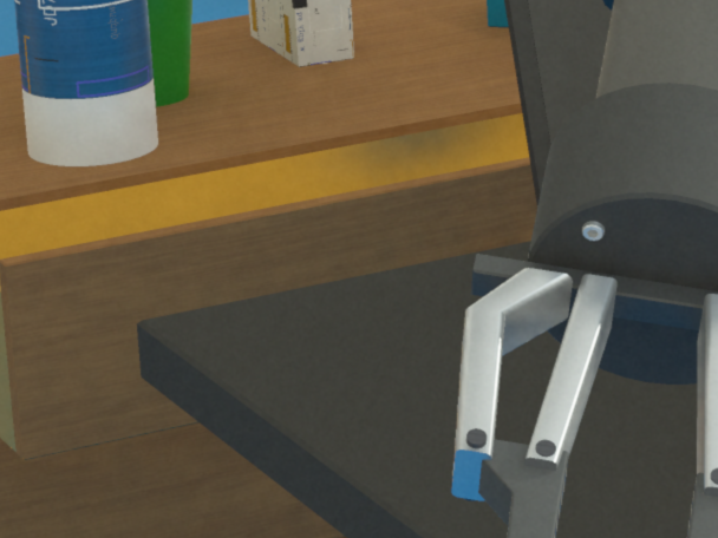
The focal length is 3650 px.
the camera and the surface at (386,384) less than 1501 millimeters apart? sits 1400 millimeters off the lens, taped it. Yes
